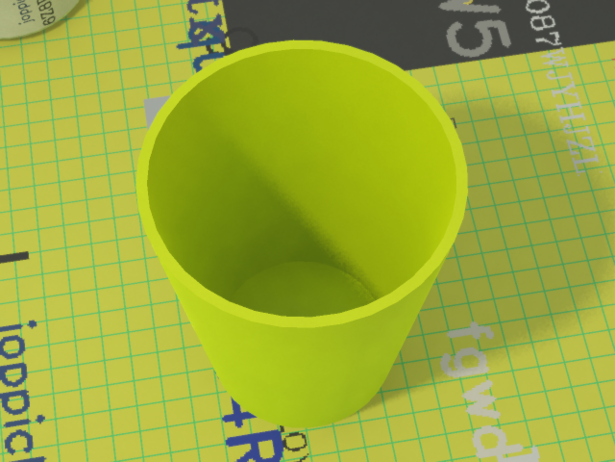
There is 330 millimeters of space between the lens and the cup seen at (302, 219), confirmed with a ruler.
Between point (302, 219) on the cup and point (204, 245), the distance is 29 millimeters.
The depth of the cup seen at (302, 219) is 330 millimeters.
